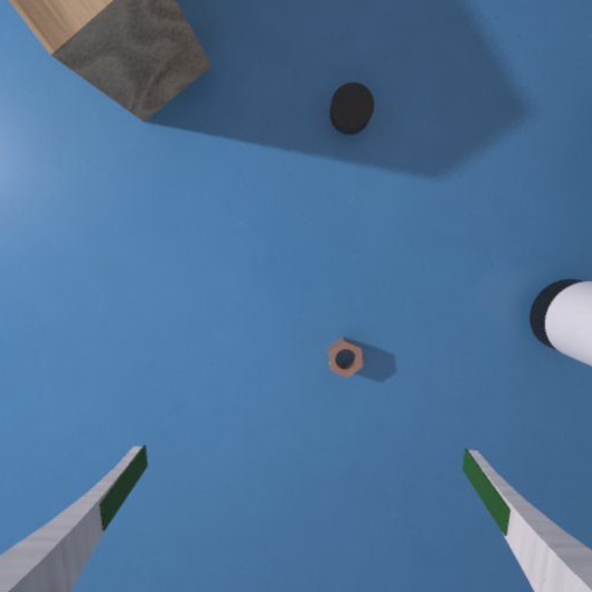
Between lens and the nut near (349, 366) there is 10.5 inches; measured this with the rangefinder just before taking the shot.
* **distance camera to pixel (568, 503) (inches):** 11.2
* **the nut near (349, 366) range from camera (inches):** 10.5
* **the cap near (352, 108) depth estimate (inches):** 9.2
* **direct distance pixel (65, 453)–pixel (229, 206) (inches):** 9.2
